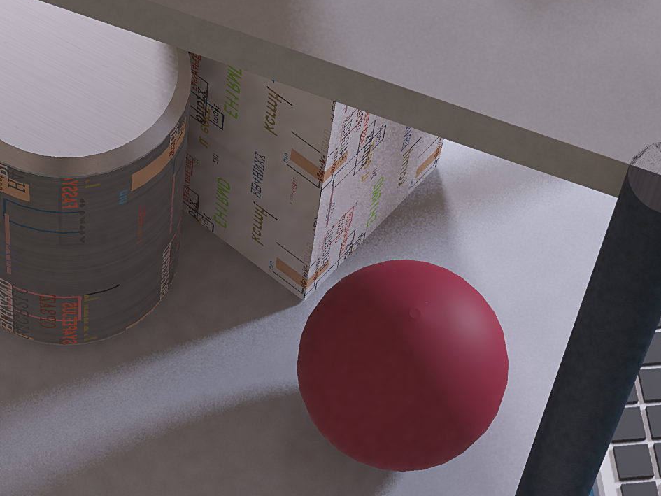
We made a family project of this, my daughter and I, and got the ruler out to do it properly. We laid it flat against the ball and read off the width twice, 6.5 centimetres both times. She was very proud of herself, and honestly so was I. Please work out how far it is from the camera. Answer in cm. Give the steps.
True size = 6.5 cm (given)
Edges: (302, 331), (502, 398)
Apparent size = √((502 - 302)² + (398 - 331)²) = 211 px
Focal length ≈ 2520 px
Depth = focal length × true size / apparent size = 2520 × 6.5 / 211 = 77.6 cm
